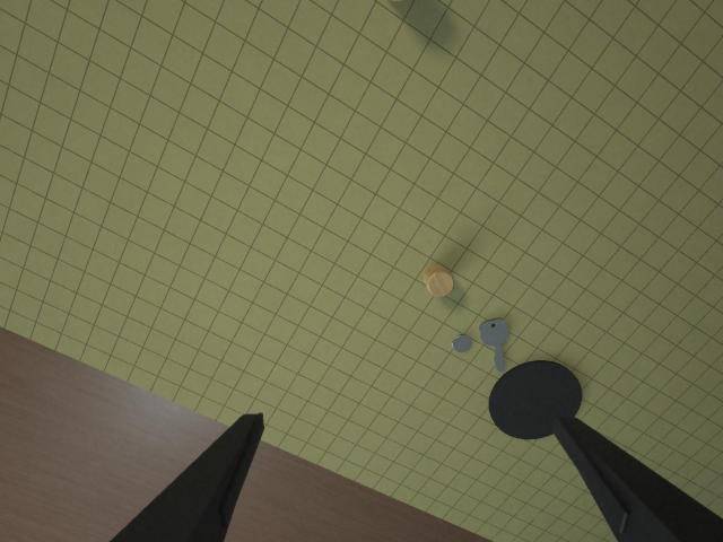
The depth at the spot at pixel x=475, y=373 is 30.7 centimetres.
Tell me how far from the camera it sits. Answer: 30.7 centimetres.
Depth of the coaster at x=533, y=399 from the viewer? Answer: 31.2 centimetres.
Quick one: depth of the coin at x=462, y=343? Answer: 29.6 centimetres.
